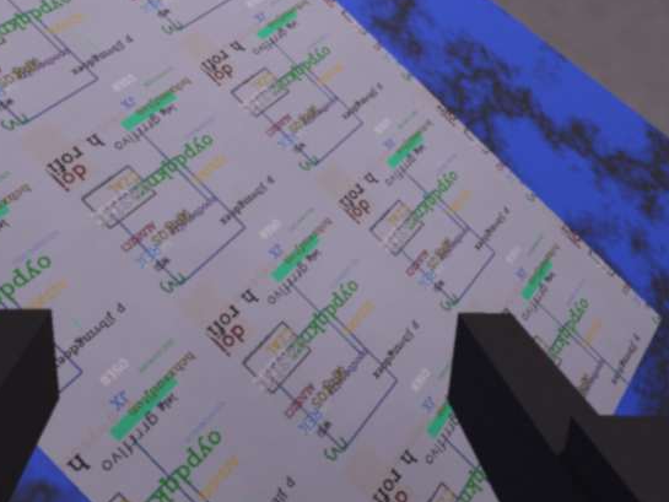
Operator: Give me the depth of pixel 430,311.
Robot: 252 mm
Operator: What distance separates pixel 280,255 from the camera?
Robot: 234 mm
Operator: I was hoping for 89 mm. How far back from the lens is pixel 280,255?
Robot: 234 mm
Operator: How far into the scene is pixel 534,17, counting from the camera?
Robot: 1829 mm
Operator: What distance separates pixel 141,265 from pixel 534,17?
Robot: 1825 mm
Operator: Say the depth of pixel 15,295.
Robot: 190 mm
